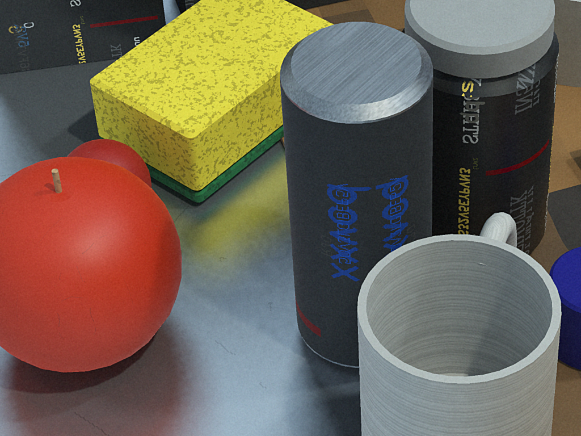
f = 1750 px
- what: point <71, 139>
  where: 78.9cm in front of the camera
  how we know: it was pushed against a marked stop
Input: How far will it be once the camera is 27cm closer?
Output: 51.9cm
